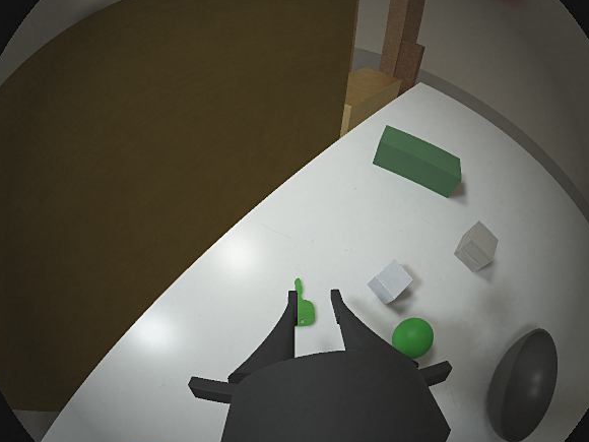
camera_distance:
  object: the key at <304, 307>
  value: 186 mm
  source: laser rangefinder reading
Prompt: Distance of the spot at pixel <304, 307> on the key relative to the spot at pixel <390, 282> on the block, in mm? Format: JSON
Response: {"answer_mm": 82}

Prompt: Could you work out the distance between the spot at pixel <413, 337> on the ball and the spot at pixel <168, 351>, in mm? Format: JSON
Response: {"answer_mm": 229}

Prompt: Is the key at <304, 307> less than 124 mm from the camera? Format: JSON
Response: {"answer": false}

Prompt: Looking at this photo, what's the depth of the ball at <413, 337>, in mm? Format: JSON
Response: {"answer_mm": 135}

